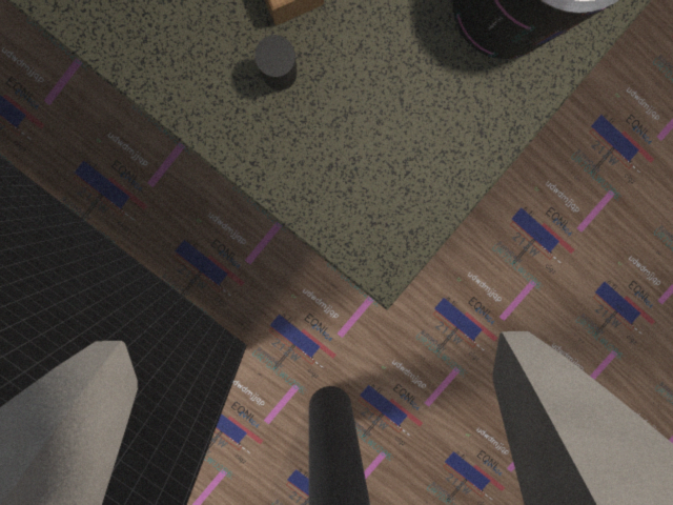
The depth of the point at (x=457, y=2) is 0.343 metres.
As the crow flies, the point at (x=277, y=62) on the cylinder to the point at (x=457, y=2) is 0.129 metres.
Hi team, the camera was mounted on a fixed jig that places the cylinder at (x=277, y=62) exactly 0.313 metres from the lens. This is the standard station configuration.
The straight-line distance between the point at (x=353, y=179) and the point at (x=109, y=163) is 0.798 metres.
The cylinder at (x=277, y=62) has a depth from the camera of 0.313 metres.
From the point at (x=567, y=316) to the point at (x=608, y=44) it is 0.845 metres.
